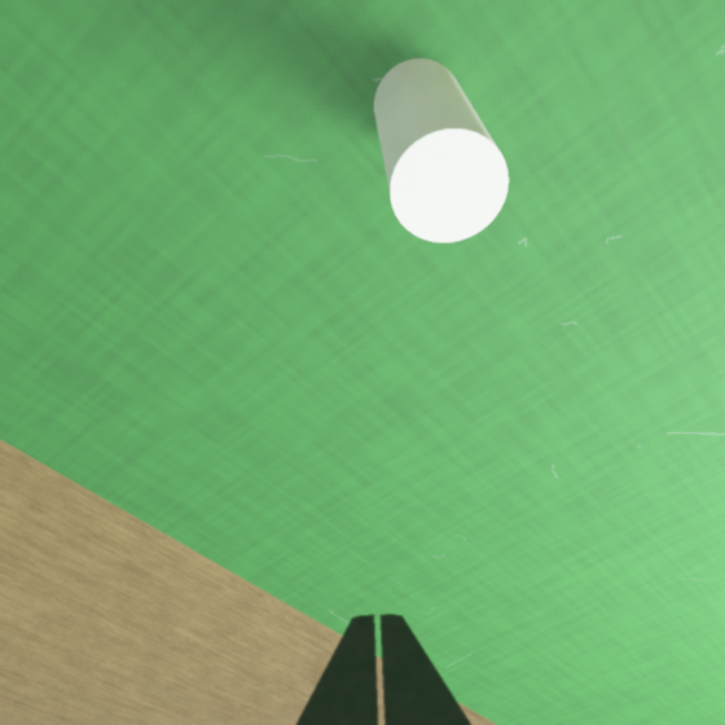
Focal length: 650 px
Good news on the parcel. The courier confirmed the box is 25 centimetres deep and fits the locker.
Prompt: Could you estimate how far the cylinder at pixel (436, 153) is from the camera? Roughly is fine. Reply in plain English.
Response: The distance between the lens and the cylinder at pixel (436, 153) is 15 centimetres.

